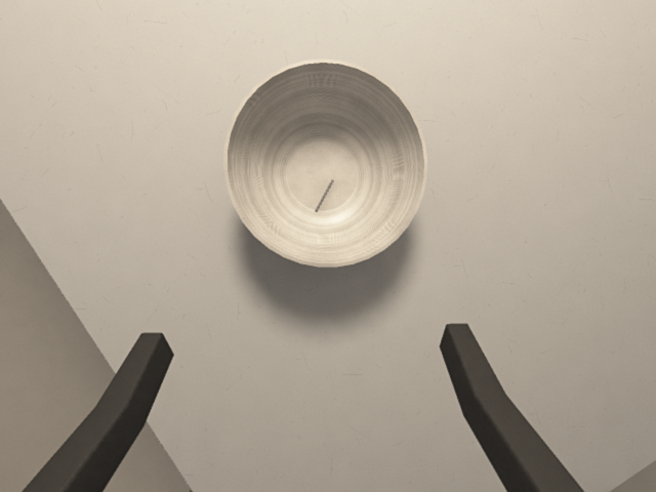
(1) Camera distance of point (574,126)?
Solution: Looks like 36.8 cm.
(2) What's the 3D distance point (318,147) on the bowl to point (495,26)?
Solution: Close to 24 cm.
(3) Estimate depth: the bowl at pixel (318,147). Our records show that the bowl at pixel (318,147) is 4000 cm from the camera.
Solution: Roughly 32.9 cm. The 4000 cm figure must have the wrong number or unit.
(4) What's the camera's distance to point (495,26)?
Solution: That's 34.9 cm.
